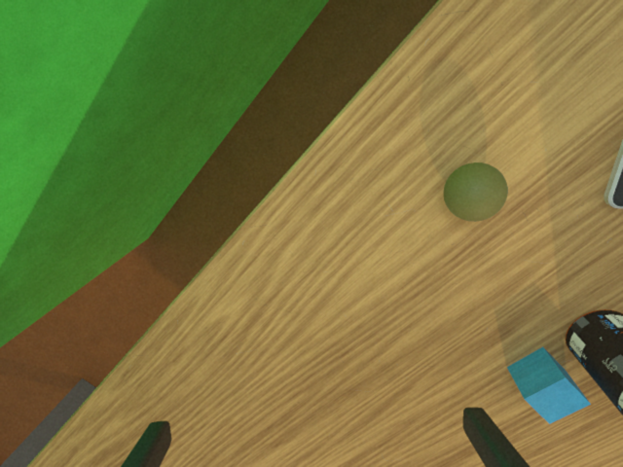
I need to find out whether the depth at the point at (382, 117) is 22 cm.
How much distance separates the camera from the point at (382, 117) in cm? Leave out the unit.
26.7

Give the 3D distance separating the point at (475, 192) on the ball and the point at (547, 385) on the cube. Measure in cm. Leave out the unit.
18.9

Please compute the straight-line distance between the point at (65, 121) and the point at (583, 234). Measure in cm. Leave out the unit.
51.3

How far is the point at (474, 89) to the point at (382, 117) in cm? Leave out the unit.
6.6

